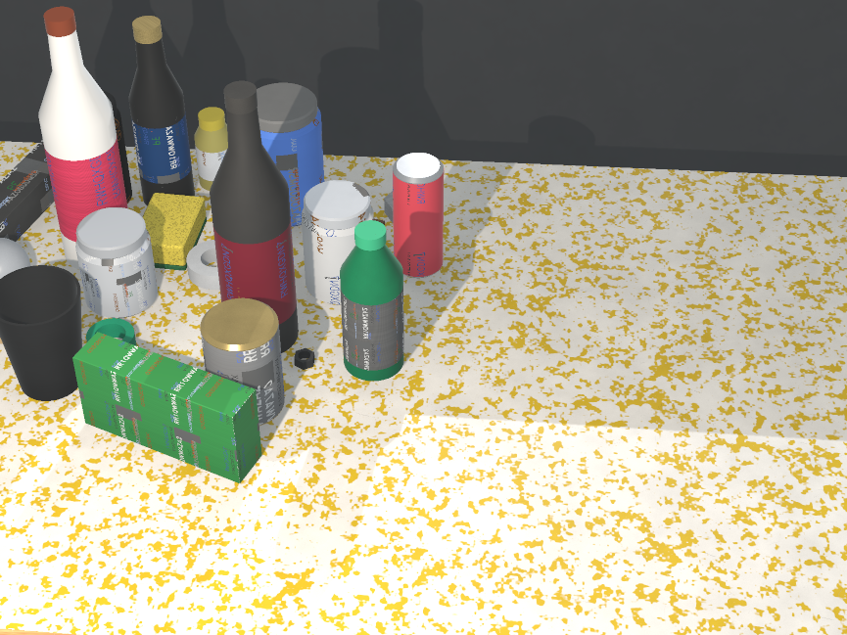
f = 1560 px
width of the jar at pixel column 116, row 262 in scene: 8 cm.
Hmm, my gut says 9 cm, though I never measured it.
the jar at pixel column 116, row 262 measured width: 8 cm.
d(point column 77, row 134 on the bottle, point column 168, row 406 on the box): 32 cm.
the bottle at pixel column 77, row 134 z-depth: 159 cm.
